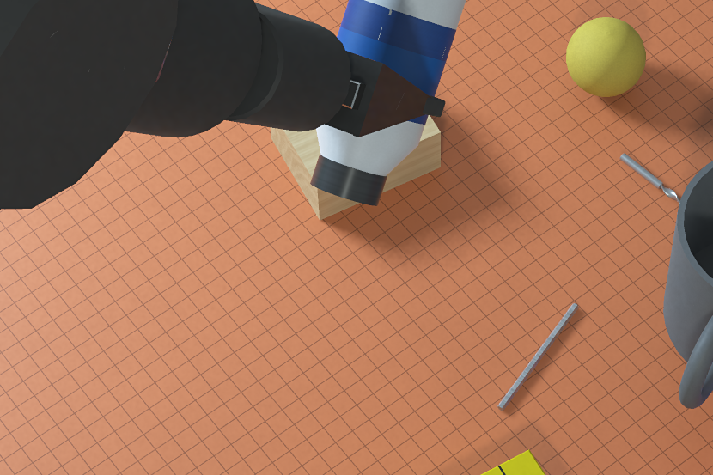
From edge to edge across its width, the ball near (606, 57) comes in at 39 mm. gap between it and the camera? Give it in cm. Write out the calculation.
Actual span = 3.9 cm (your figure)
Opposite edges: (578, 85), (633, 29)
Apparent span = sqrt((633 - 578)^2 + (85 - 29)^2) = 78 px
Focal length: about 2320 px
Distance from the camera = focal length * actual span / apparent span = 2320 * 3.9 / 78 = 116.0 cm
